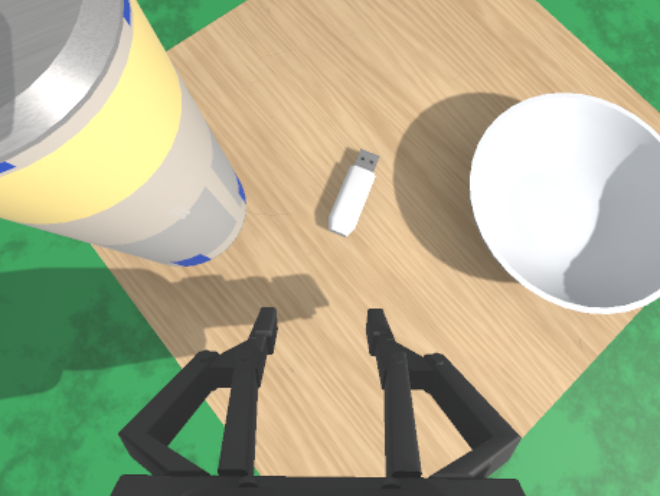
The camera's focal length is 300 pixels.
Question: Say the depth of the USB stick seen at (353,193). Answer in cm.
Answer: approximately 17 cm

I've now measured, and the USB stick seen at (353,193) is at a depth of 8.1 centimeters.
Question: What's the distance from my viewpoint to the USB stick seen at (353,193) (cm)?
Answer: 8.1 cm

